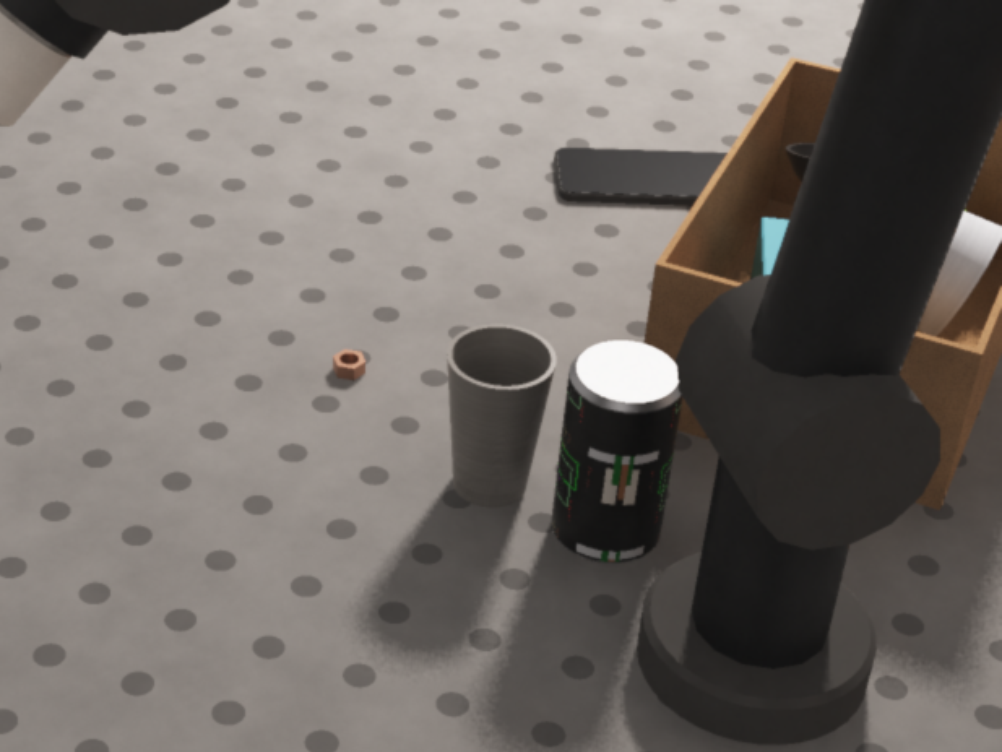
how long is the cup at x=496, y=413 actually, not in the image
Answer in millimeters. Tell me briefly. Looks like 111 mm.
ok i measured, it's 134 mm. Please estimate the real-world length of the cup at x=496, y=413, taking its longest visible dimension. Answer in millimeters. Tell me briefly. You said it's 134 mm.
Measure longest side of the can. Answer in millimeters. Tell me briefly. 161 mm end to end.
